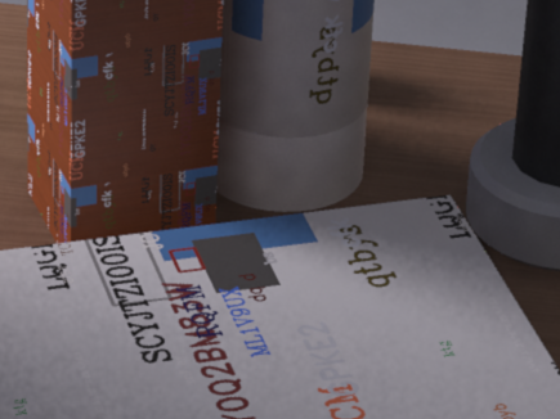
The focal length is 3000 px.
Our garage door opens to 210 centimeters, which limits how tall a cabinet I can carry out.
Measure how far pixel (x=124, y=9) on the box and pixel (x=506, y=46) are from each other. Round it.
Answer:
182 centimeters
